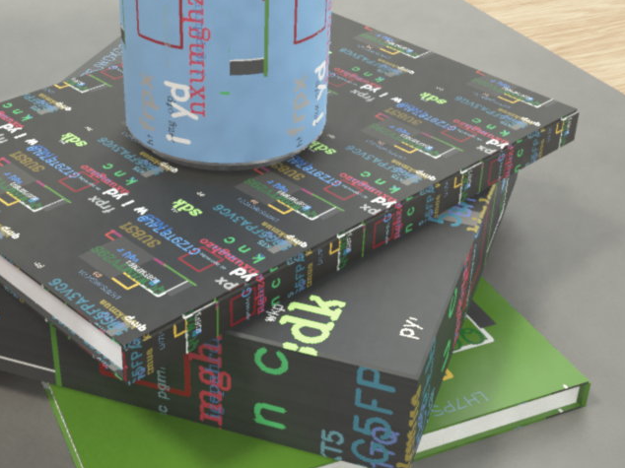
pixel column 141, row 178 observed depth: 338 mm
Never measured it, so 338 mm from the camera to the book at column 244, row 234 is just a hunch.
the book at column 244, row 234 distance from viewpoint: 313 mm
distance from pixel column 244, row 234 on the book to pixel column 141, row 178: 45 mm
